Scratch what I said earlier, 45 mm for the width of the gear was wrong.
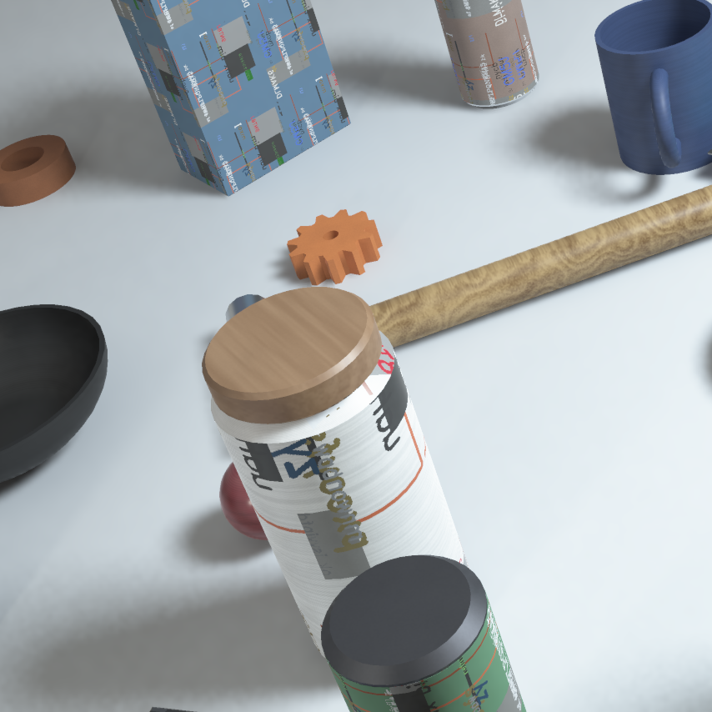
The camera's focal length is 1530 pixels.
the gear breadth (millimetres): 52
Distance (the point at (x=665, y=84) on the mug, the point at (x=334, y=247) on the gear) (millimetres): 207
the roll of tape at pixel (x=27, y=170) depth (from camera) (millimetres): 1058
